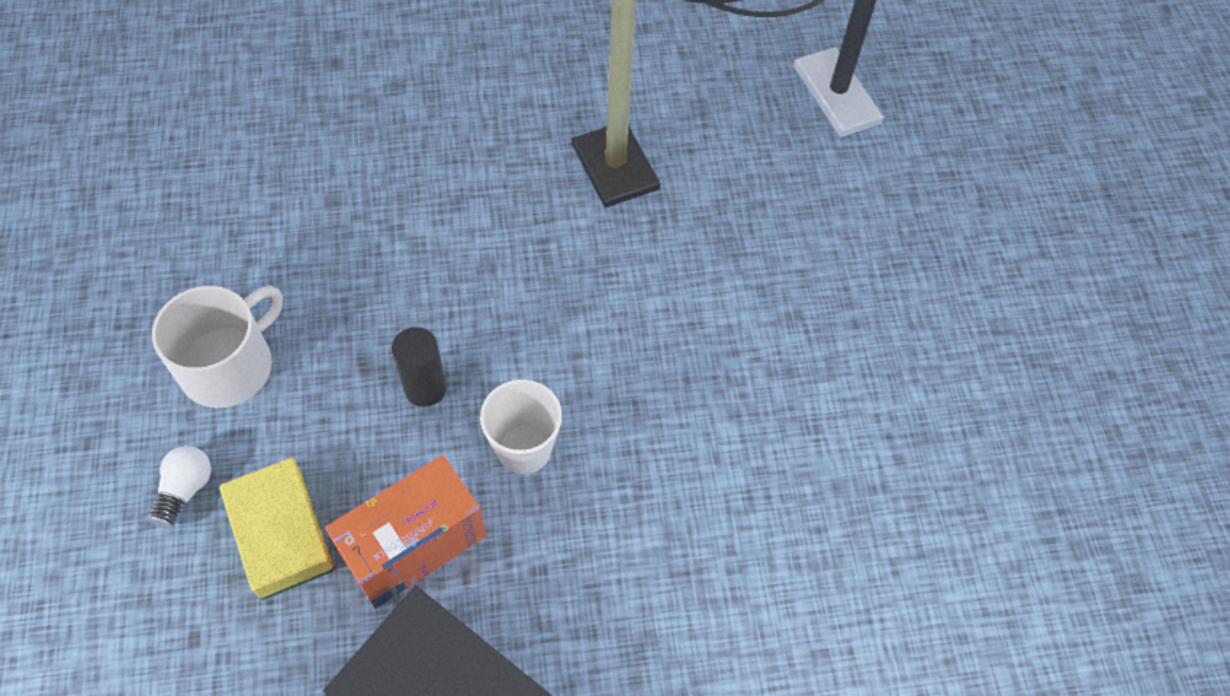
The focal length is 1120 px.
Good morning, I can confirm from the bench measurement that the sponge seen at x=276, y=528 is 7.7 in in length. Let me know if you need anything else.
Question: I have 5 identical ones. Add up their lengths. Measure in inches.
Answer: 38.5

